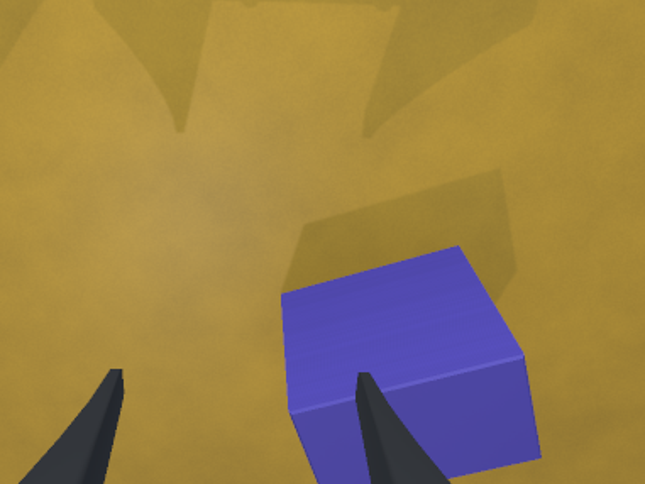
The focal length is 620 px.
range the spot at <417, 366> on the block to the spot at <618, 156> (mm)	97
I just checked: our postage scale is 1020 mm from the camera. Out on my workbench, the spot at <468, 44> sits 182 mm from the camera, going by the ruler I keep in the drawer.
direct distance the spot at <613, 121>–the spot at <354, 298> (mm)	96
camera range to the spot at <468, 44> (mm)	182
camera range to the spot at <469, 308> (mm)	185
